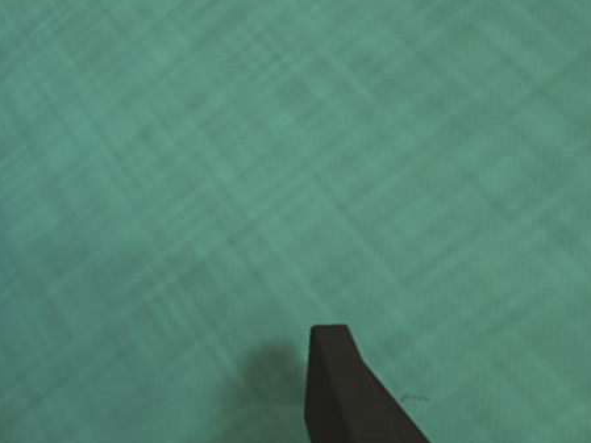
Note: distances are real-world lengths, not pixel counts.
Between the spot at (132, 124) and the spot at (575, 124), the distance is 8.9cm.
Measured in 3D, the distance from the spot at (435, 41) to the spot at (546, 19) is 2cm.
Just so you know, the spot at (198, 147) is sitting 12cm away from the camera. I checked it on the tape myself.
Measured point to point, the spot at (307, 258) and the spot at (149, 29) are 6.7cm apart.
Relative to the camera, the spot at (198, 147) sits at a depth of 12cm.
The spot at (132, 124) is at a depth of 12.3cm.
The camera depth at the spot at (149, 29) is 12.7cm.
